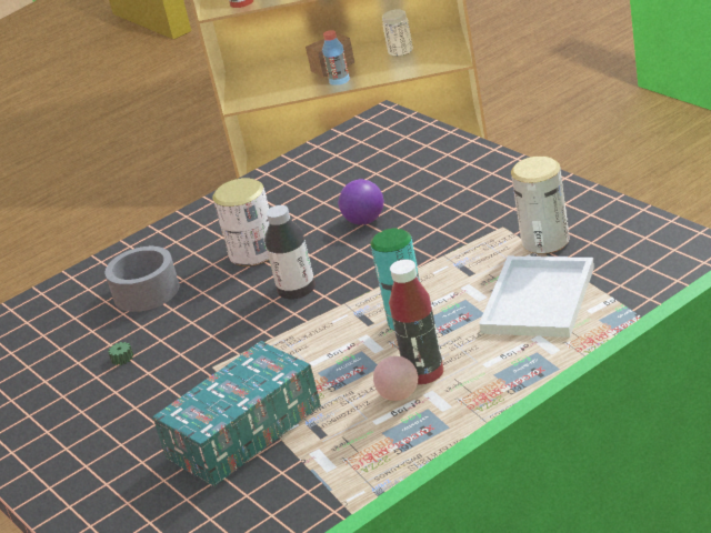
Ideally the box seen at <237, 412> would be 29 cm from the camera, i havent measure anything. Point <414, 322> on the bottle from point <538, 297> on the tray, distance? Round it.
23 cm
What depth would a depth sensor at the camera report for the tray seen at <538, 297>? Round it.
199 cm
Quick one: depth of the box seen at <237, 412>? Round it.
179 cm
